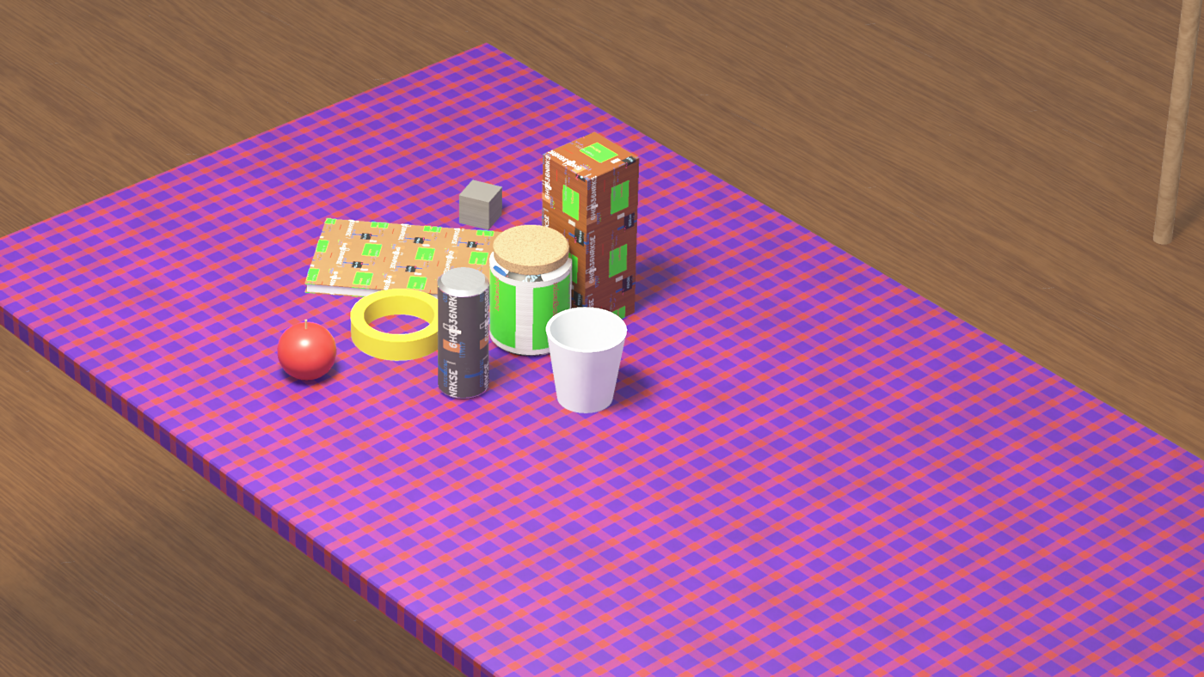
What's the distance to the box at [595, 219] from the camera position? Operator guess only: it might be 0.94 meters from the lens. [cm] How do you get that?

Physical span ≈ 18.4 cm
Edge pixels: (587, 307), (591, 133)
Span in the image = √((591 - 587)² + (307 - 133)²) = 174 px
Focal length ≈ 3620 px
Depth = focal length · physical span / span in the image = 3620 · 18.4 / 174 = 382.8 cm
